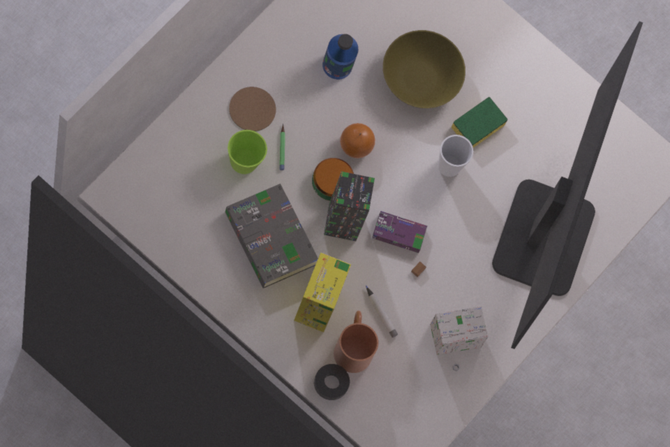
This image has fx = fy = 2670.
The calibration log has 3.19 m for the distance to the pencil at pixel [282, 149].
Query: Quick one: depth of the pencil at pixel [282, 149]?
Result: 3.19 m
